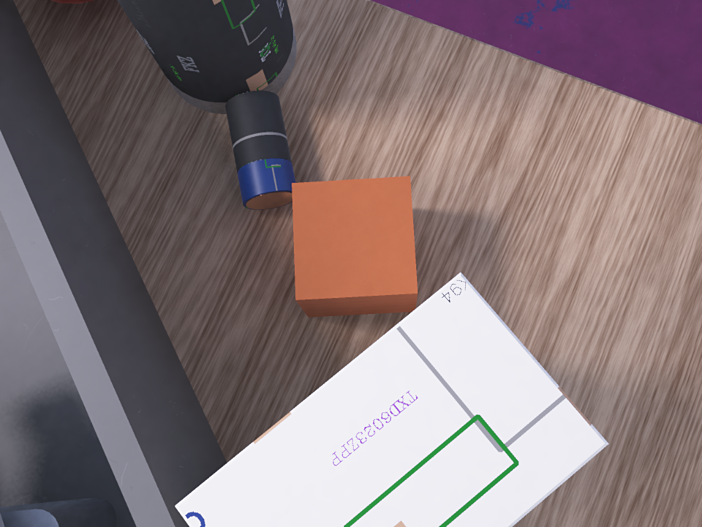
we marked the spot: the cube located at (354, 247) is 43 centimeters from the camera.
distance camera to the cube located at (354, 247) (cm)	43
